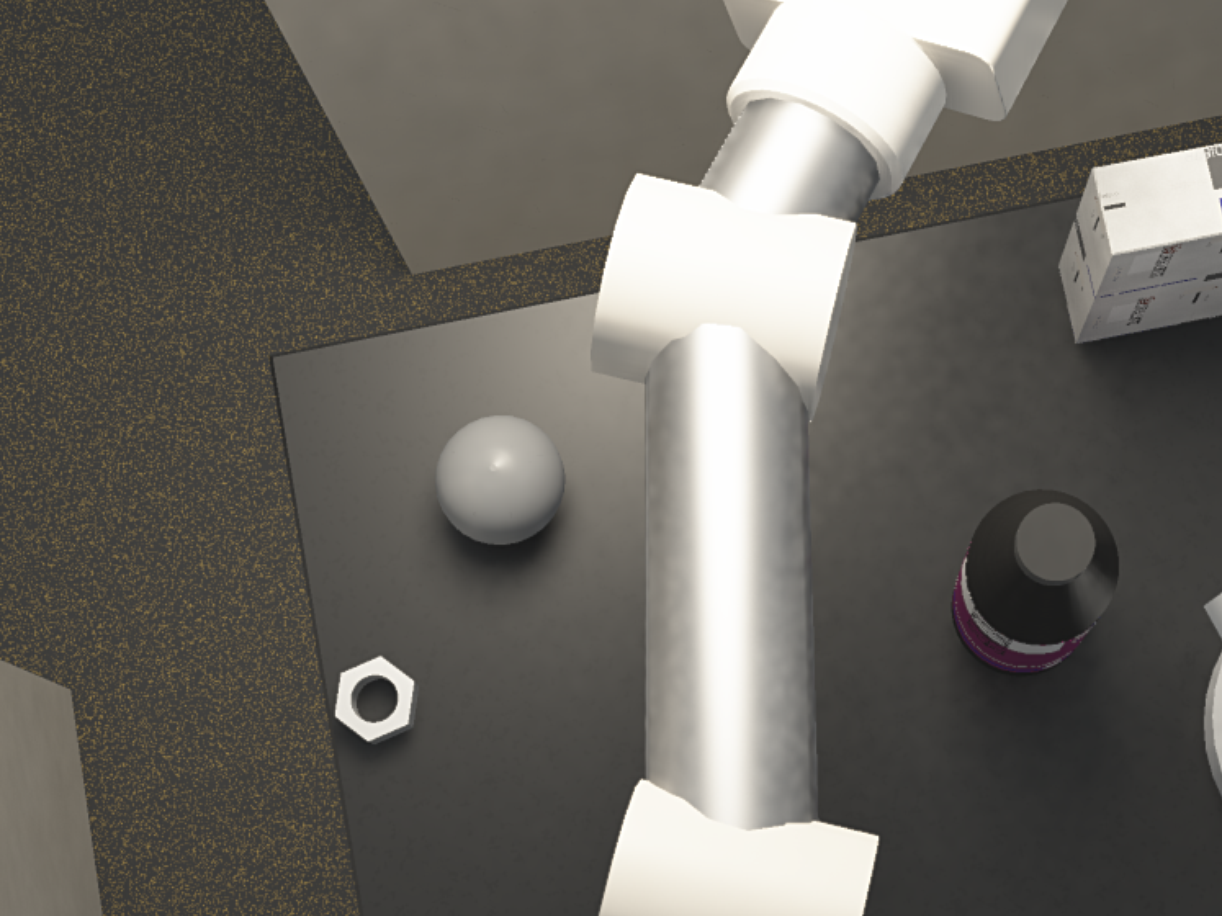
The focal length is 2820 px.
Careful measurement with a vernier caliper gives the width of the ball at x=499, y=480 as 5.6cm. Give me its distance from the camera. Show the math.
Physical size ~ 5.6 cm (given)
Edge pixels: (454, 525), (546, 433)
Apparent size = sqrt((546 - 454)**2 + (525 - 433)**2) = 130 px
Depth = focal length * physical size / apparent size = 2820 * 5.6 / 130 = 121.5 cm
